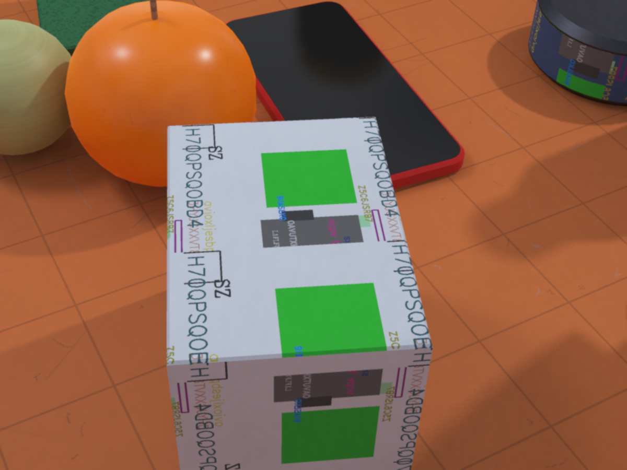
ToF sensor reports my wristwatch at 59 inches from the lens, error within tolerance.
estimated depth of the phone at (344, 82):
17.8 inches.
